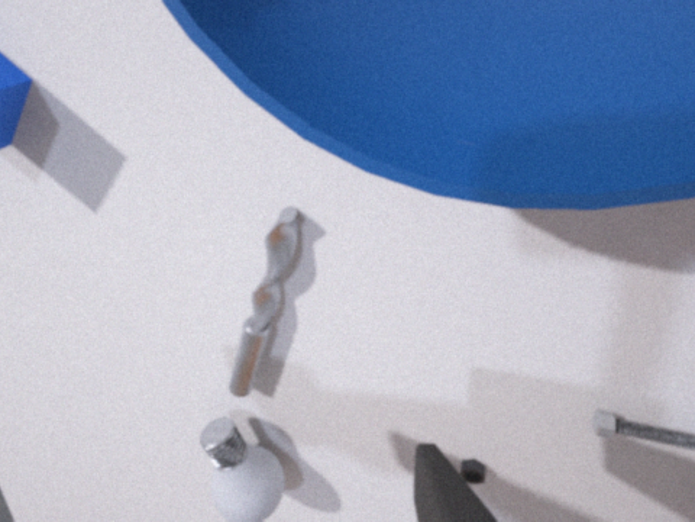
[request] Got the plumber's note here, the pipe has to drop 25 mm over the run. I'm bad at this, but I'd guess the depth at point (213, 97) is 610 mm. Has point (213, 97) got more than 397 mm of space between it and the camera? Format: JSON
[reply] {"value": false}
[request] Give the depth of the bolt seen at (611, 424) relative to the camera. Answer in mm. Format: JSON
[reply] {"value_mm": 161}
